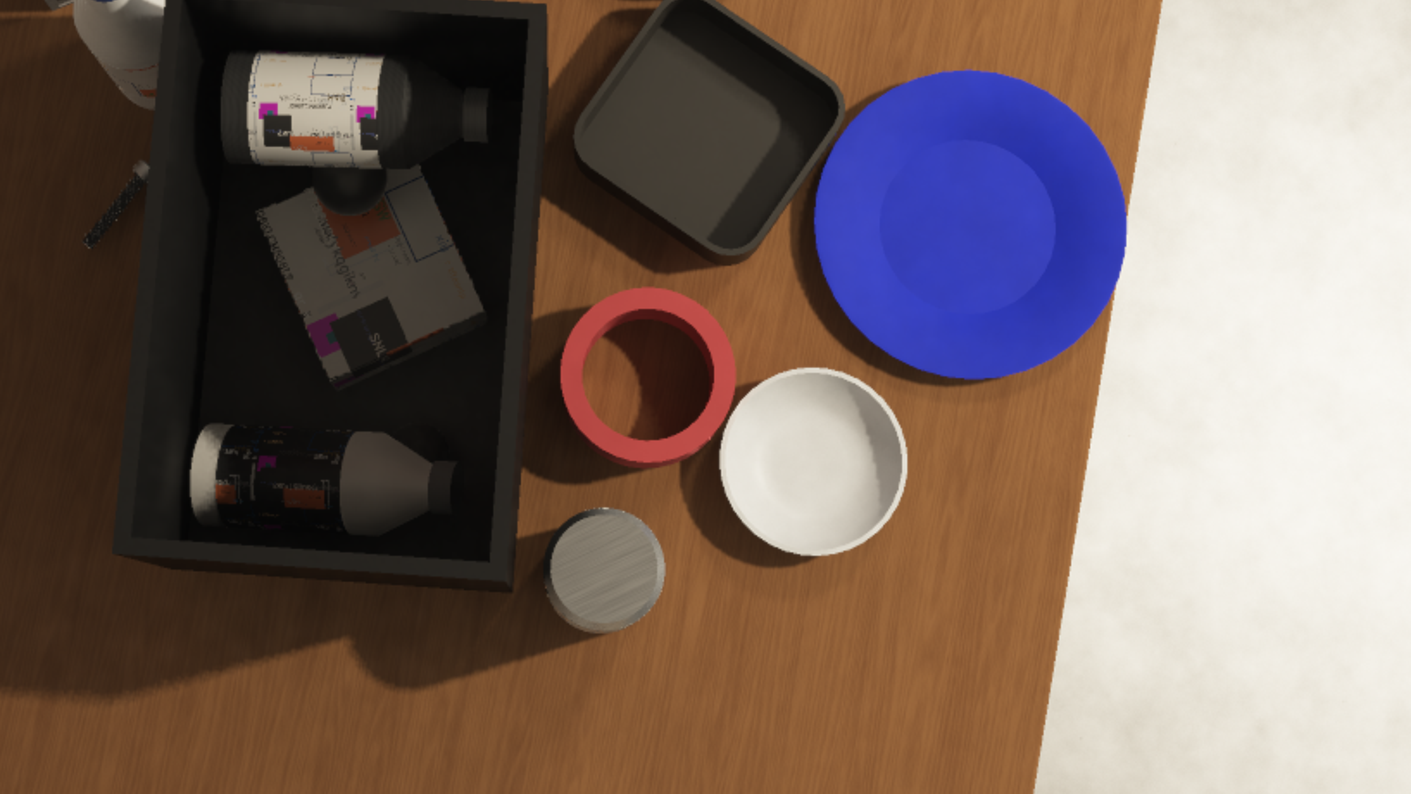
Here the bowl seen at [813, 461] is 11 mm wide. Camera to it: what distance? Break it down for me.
11 mm can't be right, so I'll go by the picture.
True span ≈ 10.8 cm
Edges: (747, 394), (880, 527)
Span in the image = √((880 − 747)² + (527 − 394)²) = 188 px
Focal length ≈ 2790 px
Distance from the camera = focal length × true span / span in the image = 2790 × 10.8 / 188 = 160.3 cm
